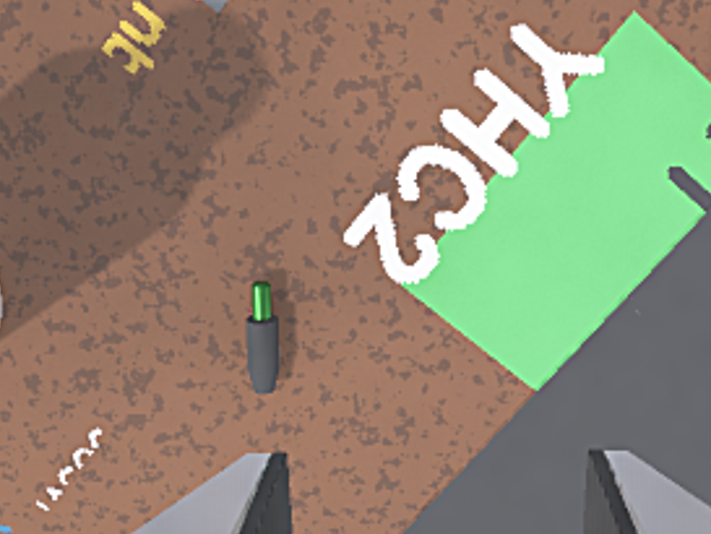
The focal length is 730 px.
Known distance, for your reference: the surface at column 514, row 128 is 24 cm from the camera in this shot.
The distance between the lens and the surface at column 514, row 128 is 24 cm.
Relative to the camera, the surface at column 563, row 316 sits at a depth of 25.5 cm.
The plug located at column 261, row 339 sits 25.9 cm from the camera.
